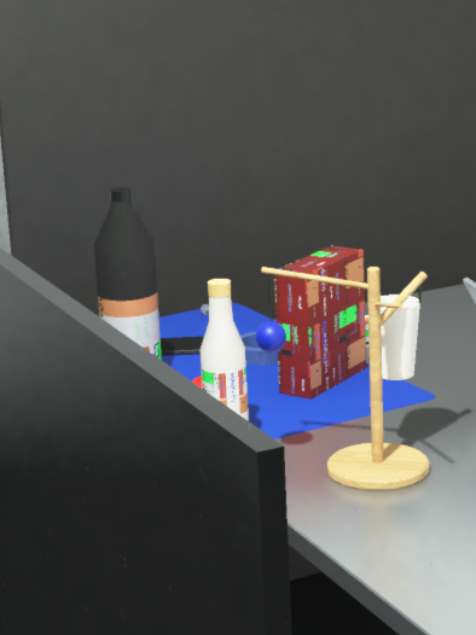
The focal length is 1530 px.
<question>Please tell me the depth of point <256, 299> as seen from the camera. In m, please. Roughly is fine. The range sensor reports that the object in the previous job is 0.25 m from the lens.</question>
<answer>2.9 m</answer>
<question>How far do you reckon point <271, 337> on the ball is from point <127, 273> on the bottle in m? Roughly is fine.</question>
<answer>0.3 m</answer>
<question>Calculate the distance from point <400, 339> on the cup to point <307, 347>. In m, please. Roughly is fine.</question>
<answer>0.3 m</answer>
